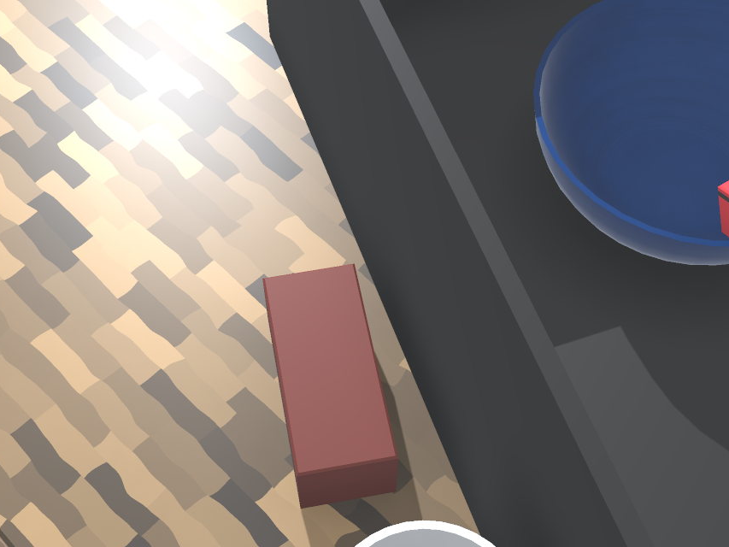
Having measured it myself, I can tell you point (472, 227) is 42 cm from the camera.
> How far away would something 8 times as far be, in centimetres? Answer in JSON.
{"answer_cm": 336}
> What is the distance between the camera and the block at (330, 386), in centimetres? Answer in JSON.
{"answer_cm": 55}
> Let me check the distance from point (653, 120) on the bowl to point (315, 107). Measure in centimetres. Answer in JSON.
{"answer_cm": 20}
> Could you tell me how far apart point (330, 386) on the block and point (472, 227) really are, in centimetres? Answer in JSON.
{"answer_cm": 16}
